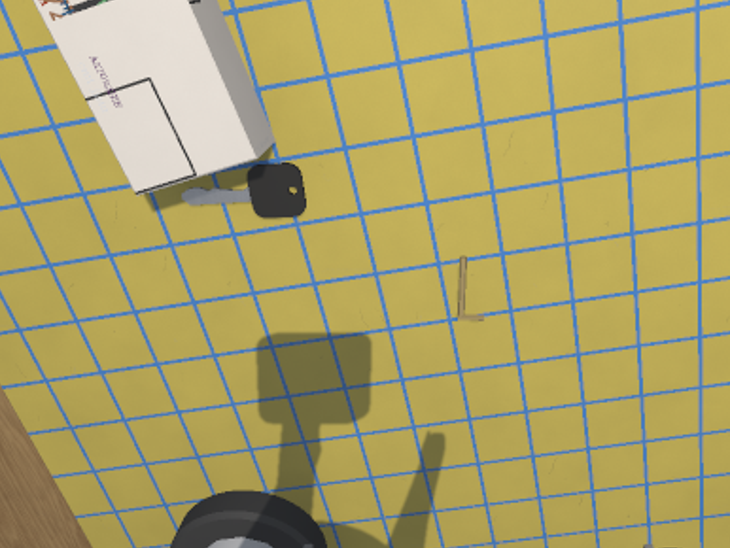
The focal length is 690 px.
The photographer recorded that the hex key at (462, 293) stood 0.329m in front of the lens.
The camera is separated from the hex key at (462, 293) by 0.329m.
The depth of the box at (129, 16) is 0.268m.
